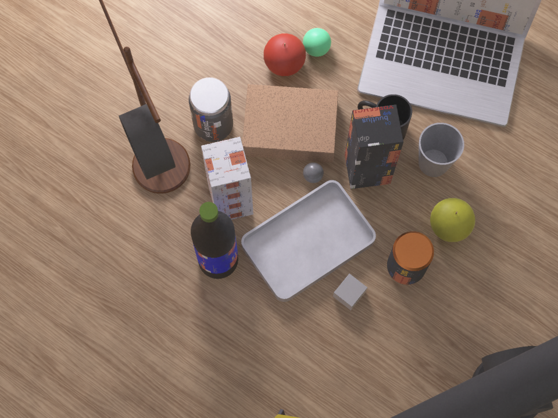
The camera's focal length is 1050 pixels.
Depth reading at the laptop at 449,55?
~6.9ft.
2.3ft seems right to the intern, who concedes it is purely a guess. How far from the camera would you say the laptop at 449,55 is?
~6.9ft.
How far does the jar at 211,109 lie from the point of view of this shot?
~6.3ft.
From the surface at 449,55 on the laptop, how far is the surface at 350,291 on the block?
~1.8ft.
